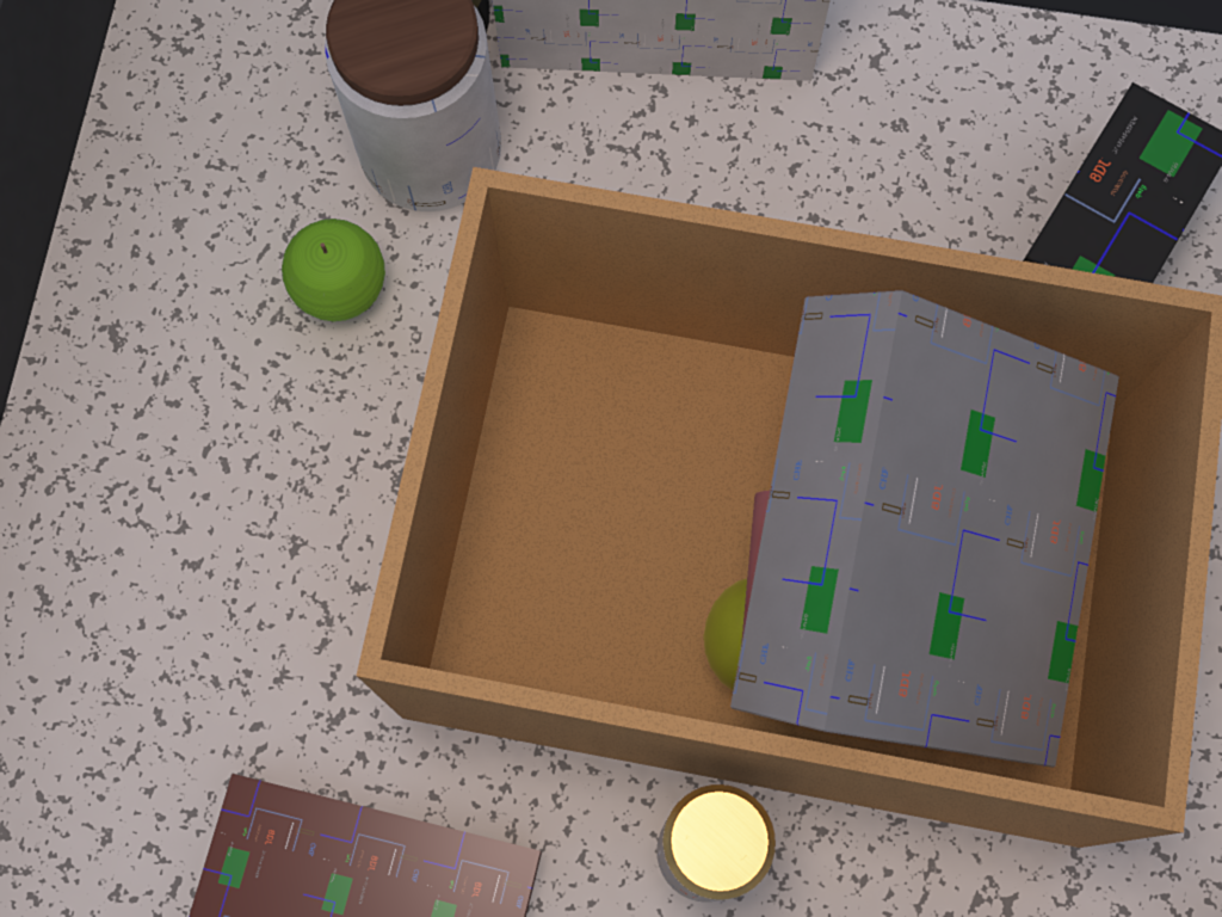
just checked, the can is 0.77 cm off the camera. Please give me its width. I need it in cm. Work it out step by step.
0.77 cm can't be right, so I'll go by the picture.
Depth ~ 76.8 cm
Edges: (667, 820), (768, 870)
Size in pixels = sqrt((768 - 667)**2 + (870 - 820)**2) = 113 px
Focal length ~ 1640 px
Actual size = depth * size in pixels / focal length = 76.8 * 113 / 1640 = 5.3 cm
